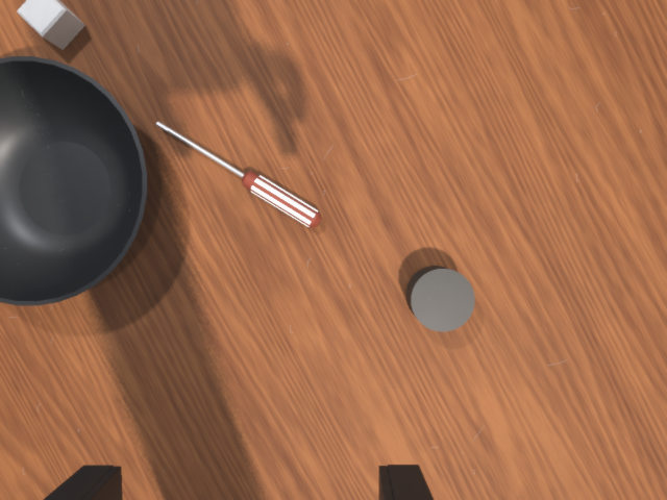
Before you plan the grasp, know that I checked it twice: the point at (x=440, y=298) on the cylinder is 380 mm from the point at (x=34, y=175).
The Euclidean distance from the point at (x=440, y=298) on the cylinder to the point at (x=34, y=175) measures 380 mm.
